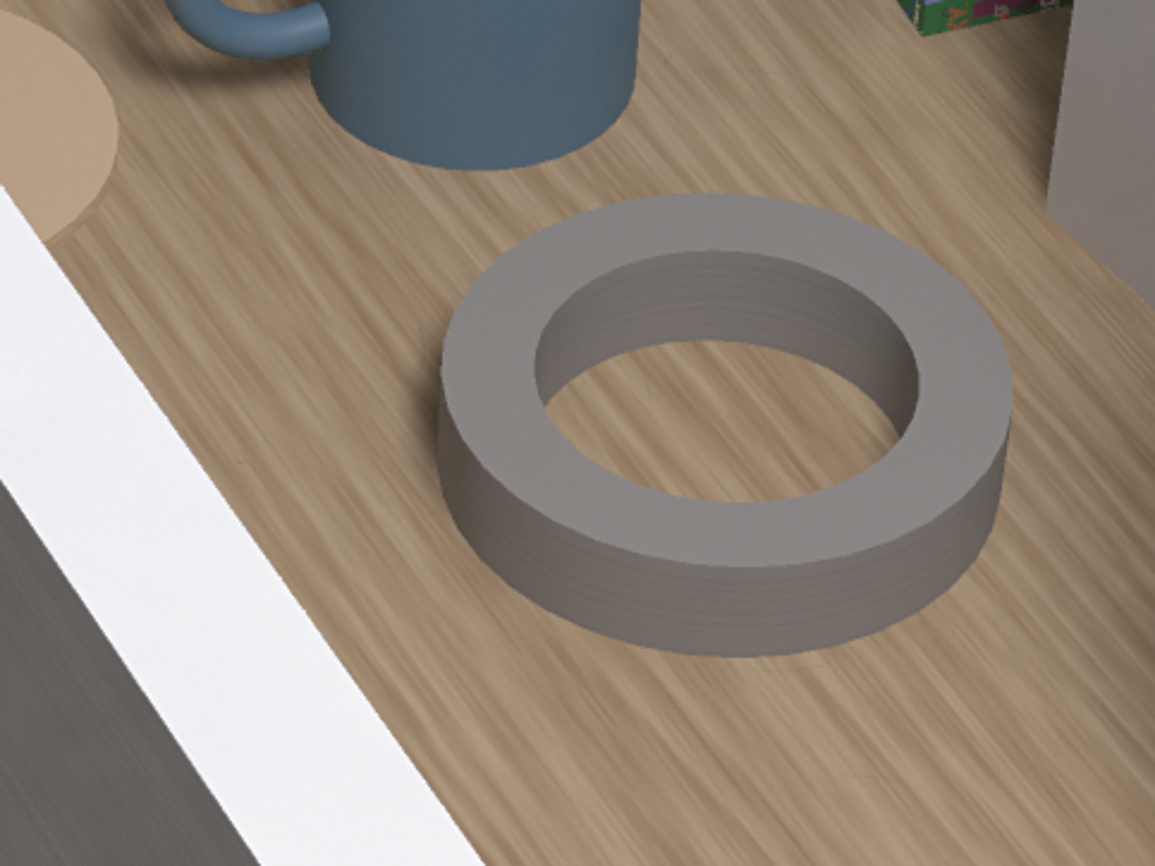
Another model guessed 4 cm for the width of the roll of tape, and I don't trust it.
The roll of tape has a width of 11 cm.
